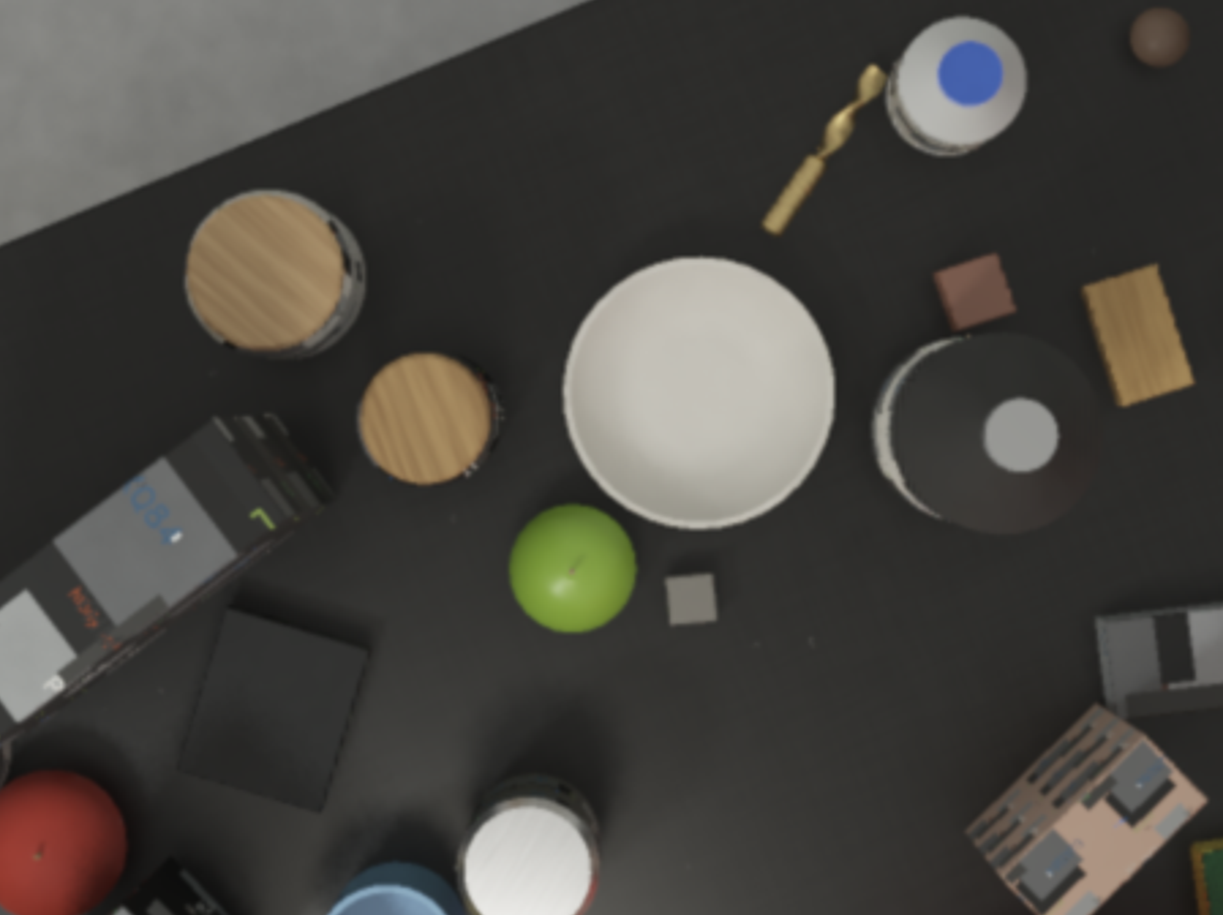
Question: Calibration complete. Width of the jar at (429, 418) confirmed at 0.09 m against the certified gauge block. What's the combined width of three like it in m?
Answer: 0.27 m

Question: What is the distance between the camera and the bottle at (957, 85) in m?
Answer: roughly 2.44 m

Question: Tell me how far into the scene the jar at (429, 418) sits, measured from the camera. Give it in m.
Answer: roughly 2.42 m

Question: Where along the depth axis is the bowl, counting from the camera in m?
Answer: roughly 2.61 m

